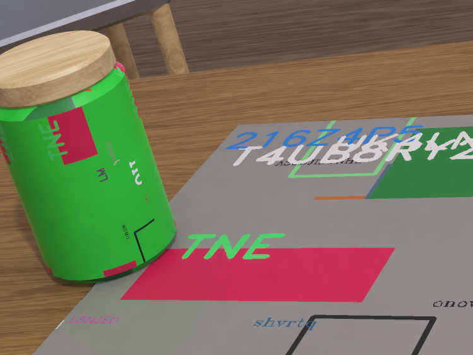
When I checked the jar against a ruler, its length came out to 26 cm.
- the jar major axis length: 26 cm
